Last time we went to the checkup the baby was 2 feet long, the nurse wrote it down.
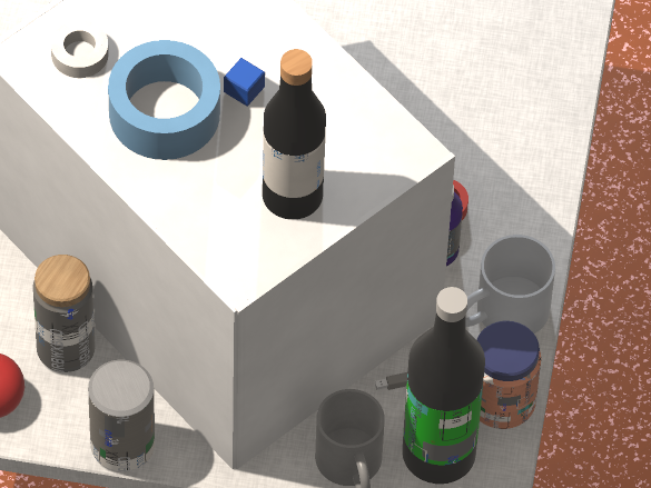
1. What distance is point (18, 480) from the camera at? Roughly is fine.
18 feet
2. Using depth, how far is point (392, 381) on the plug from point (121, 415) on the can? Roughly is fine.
1 foot
